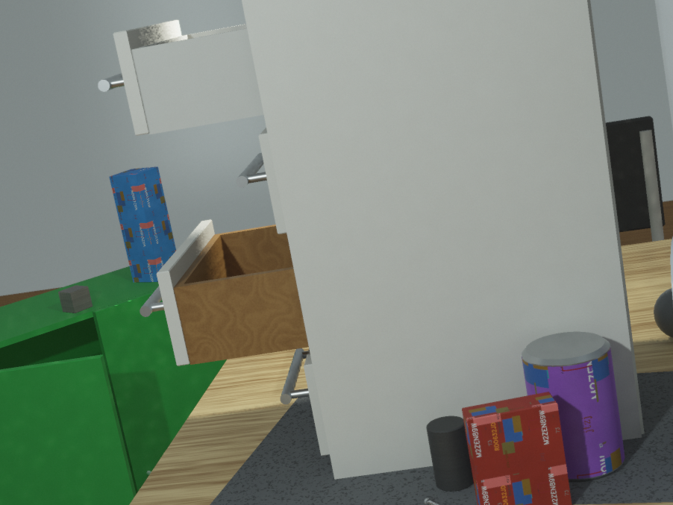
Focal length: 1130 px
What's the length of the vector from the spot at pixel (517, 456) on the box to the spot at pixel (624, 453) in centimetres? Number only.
14
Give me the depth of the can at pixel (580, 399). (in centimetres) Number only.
92.3
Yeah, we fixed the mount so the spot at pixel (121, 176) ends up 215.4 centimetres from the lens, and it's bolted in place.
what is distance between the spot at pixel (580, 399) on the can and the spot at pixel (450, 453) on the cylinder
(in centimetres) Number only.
12.1
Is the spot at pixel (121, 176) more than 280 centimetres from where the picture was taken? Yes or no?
No.
